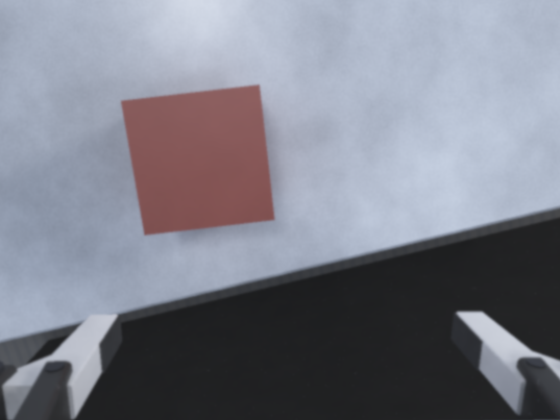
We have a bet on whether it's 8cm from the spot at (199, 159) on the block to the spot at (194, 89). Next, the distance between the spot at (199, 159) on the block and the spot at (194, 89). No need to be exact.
The distance from the spot at (199, 159) on the block to the spot at (194, 89) is 6cm.
